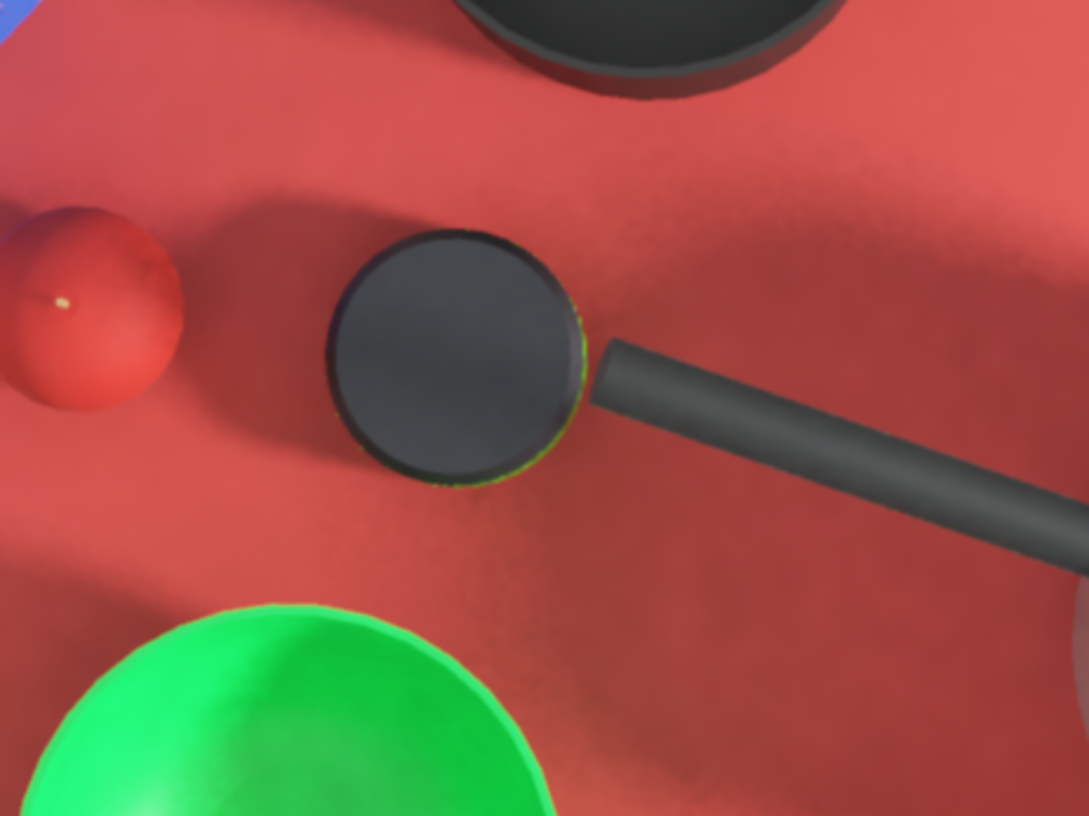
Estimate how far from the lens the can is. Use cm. about 142cm
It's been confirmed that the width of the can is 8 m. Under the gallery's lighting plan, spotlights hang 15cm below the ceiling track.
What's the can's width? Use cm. That 8 m doesn't fit this picture. I'd estimate 8cm.
